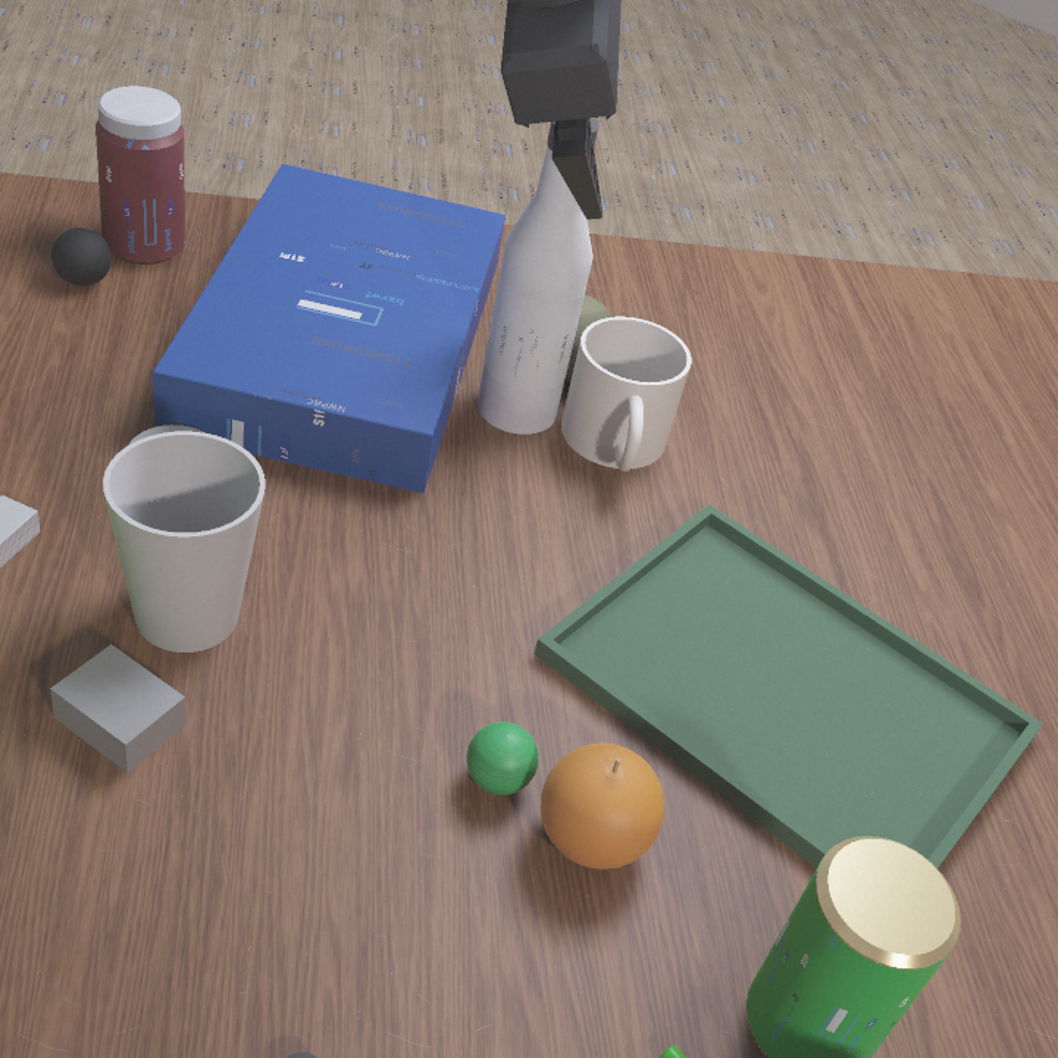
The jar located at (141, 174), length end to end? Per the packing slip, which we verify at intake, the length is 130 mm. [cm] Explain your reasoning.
Physical size = 13.0 cm (from the question)
No estimate is needed, so the answer is 13.0 cm.
